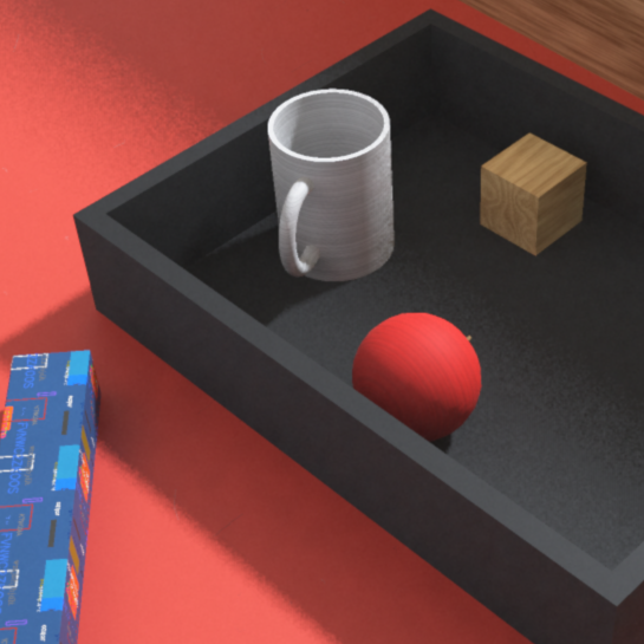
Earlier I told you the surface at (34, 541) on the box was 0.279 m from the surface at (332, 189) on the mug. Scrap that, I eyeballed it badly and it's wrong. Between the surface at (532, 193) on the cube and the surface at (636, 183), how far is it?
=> Taking depth into account, the surface at (532, 193) on the cube and the surface at (636, 183) are 0.074 m apart.
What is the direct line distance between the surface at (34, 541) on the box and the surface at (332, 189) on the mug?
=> As the crow flies, the surface at (34, 541) on the box to the surface at (332, 189) on the mug is 0.271 m.
